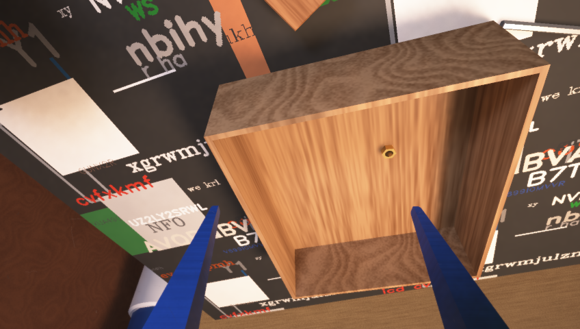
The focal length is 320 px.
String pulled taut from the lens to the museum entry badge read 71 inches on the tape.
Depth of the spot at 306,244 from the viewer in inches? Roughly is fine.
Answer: 14 inches.
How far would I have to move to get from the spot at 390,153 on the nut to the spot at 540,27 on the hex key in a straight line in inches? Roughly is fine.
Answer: 5 inches.
